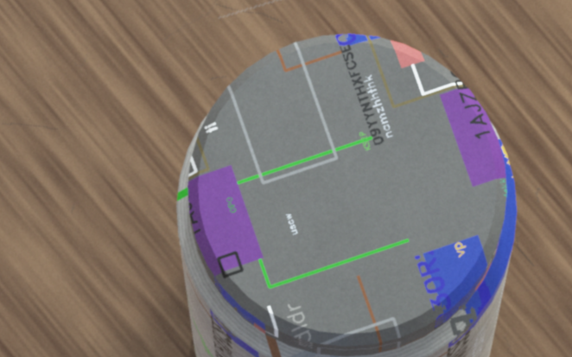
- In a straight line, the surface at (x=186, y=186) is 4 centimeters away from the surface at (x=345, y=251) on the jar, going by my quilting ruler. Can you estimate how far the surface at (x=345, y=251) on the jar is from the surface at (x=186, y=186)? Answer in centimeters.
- 4 centimeters
